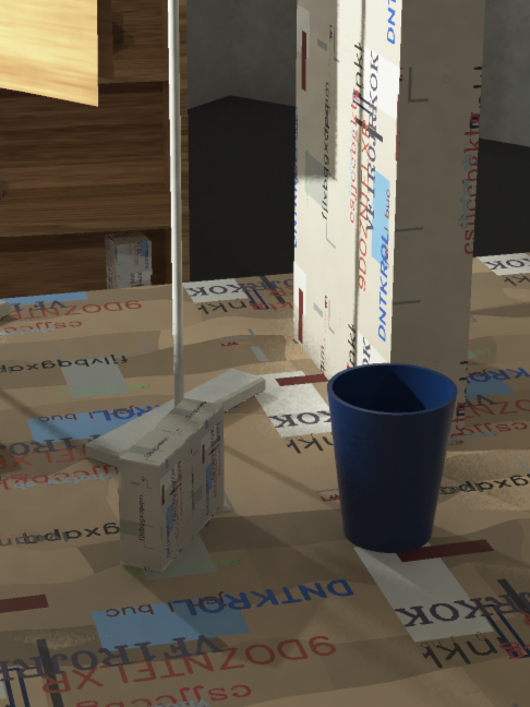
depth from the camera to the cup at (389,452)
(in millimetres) 989
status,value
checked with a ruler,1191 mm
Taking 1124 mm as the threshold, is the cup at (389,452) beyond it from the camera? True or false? True.
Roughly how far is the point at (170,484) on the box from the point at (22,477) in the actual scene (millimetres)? 191
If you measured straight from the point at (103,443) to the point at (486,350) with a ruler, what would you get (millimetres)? 405
